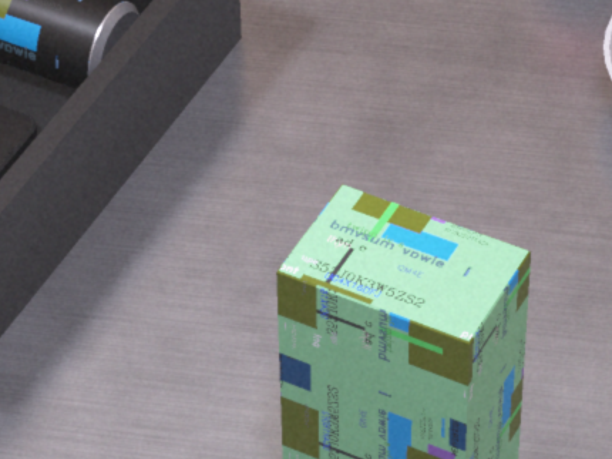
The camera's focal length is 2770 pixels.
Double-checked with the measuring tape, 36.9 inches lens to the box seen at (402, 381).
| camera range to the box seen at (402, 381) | 36.9 inches |
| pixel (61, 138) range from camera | 42.7 inches |
